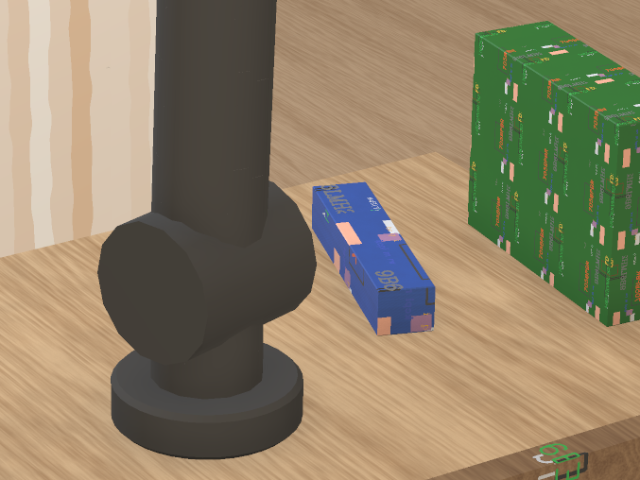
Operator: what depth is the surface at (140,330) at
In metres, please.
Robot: 2.28 metres
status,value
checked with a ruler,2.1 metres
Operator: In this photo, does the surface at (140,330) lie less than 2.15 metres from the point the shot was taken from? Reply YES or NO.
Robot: YES
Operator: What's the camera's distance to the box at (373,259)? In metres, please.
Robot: 2.31 metres
